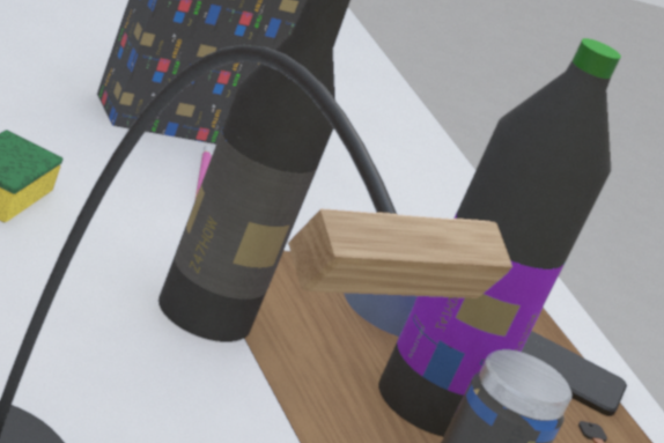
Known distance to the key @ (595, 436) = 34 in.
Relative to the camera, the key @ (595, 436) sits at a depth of 34 in.
